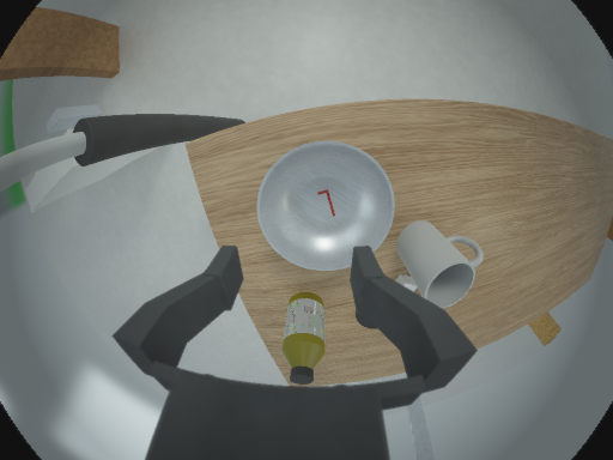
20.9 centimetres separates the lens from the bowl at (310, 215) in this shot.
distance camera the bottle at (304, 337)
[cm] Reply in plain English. 19.4 centimetres.
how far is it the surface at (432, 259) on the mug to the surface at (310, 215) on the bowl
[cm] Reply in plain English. It comes to 11.8 centimetres.
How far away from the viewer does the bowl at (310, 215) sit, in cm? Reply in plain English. 20.9 centimetres.
